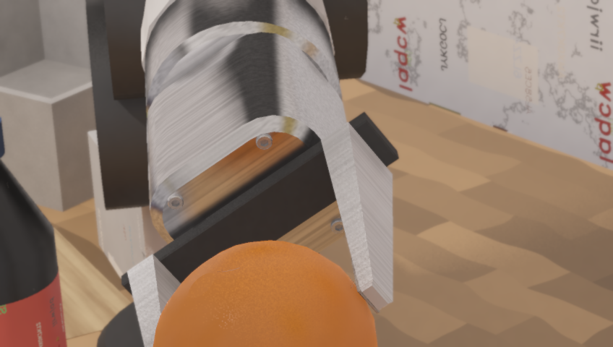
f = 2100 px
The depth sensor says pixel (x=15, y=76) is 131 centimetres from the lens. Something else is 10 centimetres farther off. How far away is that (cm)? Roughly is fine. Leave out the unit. 141
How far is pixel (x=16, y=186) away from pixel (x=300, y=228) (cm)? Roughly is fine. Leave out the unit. 18
